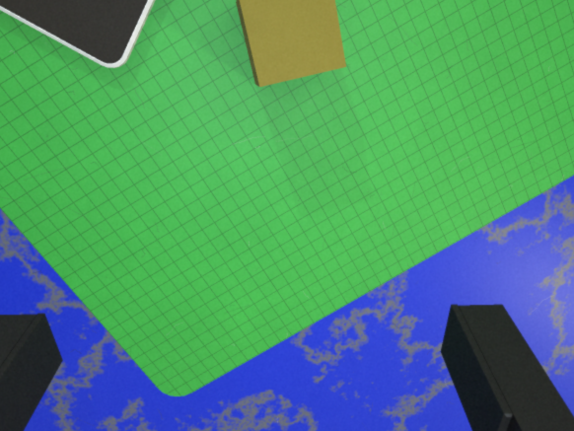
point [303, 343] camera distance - 32 cm.
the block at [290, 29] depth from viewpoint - 21.1 cm.
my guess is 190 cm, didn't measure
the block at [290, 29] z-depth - 21.1 cm.
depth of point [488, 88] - 27.7 cm.
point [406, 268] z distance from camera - 31 cm.
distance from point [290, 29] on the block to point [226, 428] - 28.3 cm.
